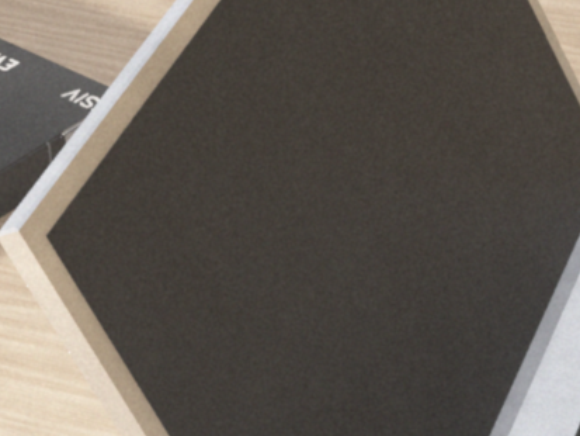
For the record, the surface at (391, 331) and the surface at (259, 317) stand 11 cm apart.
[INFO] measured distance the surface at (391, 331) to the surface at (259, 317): 11 cm
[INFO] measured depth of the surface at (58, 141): 147 cm
